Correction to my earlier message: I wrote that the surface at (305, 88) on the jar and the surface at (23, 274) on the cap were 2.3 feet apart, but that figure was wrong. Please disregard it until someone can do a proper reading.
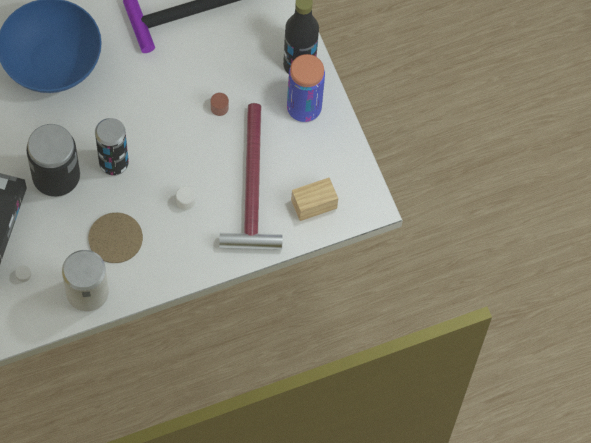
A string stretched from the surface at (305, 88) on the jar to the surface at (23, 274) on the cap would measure 1.9 feet.
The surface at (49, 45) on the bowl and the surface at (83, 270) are 1.6 feet apart.
